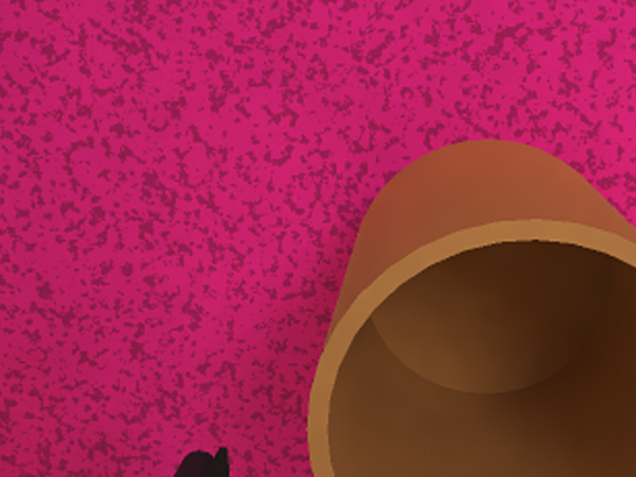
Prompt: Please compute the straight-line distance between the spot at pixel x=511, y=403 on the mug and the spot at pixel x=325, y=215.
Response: 6.3 centimetres.

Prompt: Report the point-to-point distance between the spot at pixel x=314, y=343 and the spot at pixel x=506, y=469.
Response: 6.1 centimetres.

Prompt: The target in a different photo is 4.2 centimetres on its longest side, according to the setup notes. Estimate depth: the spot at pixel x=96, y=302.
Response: 21.8 centimetres.

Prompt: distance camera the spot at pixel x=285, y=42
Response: 19.6 centimetres.

